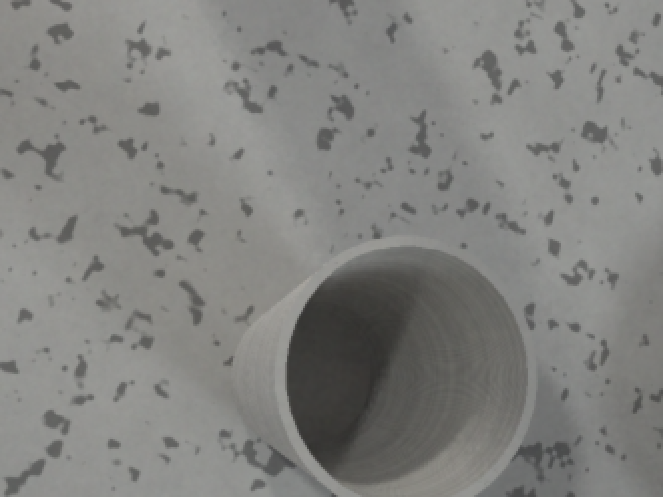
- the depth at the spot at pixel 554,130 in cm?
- about 49.1 cm
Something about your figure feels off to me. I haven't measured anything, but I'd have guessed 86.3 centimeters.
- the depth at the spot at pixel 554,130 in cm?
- about 49.1 cm
